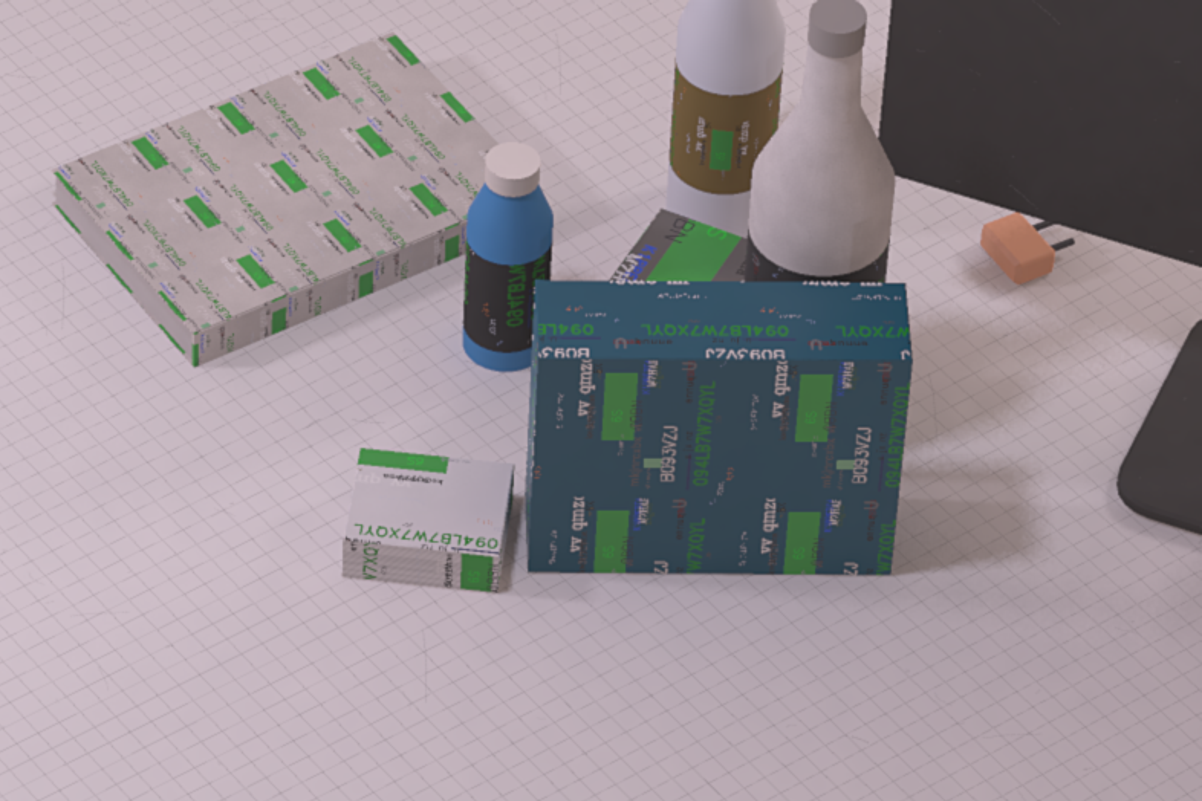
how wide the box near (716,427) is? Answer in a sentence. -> Edge to edge, the box near (716,427) spans 0.2 metres.
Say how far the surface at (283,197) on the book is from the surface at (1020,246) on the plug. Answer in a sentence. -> The straight-line distance between the surface at (283,197) on the book and the surface at (1020,246) on the plug is 0.42 metres.
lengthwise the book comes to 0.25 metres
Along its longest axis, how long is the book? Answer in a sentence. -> The span of the book along its longest direction is 0.25 metres.
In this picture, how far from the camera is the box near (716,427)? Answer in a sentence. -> Relative to the camera, the box near (716,427) sits at a depth of 3.91 metres.
